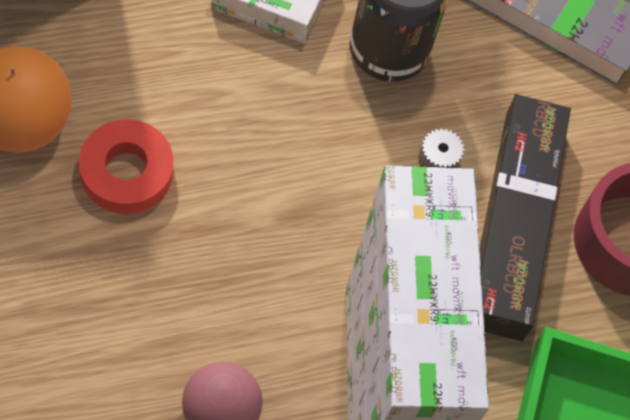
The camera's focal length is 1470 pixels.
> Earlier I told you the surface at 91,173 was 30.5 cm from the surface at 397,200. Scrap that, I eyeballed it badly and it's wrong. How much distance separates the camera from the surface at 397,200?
91.3 cm
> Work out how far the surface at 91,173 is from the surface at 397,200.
29.5 cm
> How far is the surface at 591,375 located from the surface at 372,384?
22.9 cm
